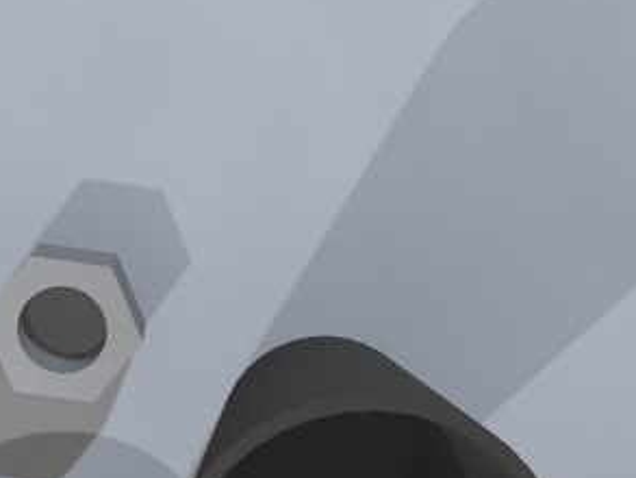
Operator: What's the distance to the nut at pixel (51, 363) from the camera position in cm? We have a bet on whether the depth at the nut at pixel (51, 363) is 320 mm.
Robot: 27.2 centimetres
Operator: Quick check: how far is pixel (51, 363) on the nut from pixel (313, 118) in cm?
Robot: 8.4 centimetres
